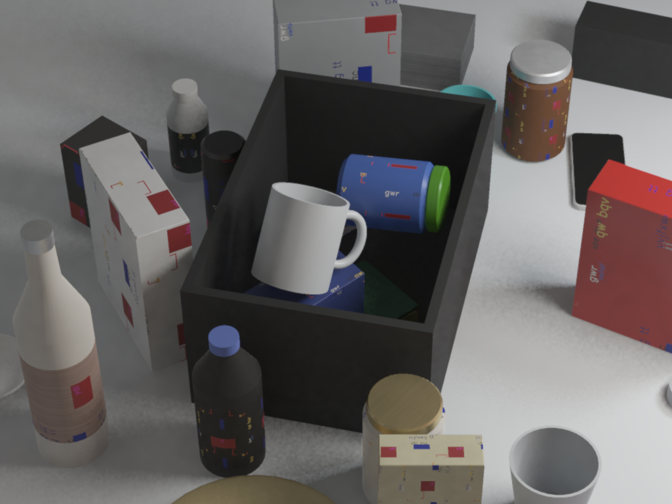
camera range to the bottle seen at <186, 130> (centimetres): 197
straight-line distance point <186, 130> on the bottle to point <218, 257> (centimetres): 28
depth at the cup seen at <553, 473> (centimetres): 165
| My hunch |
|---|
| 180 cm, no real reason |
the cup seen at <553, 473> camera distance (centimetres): 165
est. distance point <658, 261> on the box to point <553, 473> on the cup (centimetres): 26
